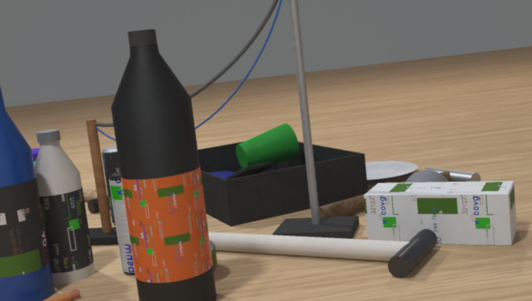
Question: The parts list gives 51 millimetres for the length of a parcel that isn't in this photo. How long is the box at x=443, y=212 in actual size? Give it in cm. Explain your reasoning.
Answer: Distance from the camera: about 92.3 cm
Edge pixels: (365, 213), (516, 213)
Size in the image = 516 - 365 = 151 px
Focal length: about 700 px
Physical size = distance from the camera * size in the image / focal length = 92.3 * 151 / 700 = 19.9 cm
